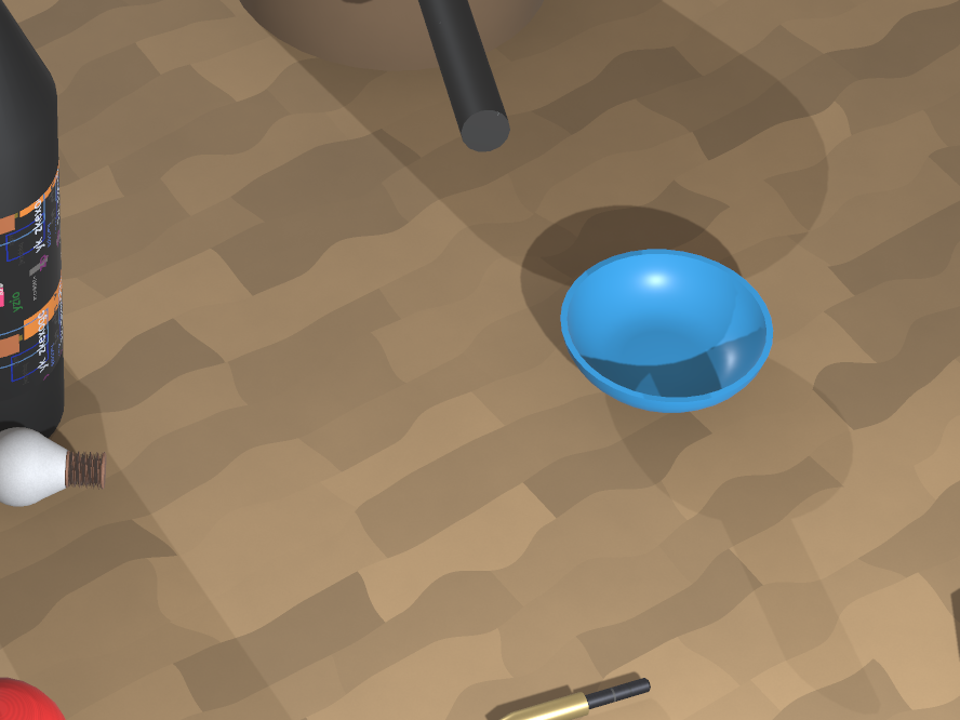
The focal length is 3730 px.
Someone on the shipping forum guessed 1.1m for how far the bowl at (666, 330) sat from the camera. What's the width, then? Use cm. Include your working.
Distance from the camera ≈ 169.3 cm
Edge pixels: (562, 331), (772, 331)
Apparent size = 772 - 562 = 210 px
Physical size = distance from the camera × apparent size / focal length = 169.3 × 210 / 3730 = 9.5 cm
